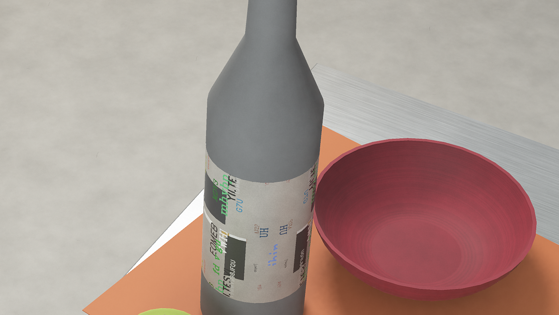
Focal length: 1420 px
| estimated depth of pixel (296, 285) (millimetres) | 994 |
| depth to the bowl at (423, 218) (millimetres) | 1118 |
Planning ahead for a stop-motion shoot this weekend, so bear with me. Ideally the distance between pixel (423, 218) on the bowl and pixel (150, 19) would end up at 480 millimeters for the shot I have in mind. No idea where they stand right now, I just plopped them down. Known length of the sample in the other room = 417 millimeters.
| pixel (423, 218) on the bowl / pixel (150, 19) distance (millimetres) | 1353 |
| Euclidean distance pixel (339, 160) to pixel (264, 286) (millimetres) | 162 |
